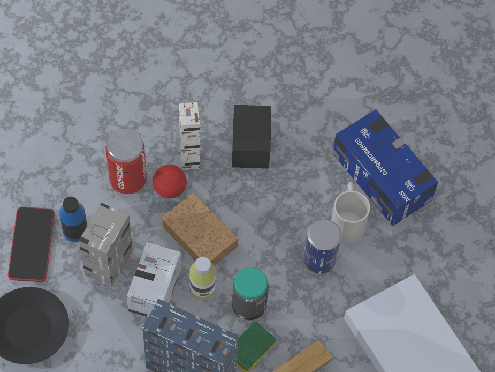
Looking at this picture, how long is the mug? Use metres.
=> 0.1 m
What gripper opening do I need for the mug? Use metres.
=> 0.07 m
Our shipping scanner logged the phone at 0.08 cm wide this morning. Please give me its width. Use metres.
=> 0.08 cm can't be right. It looks like about 0.08 m.
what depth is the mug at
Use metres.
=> 2.89 m
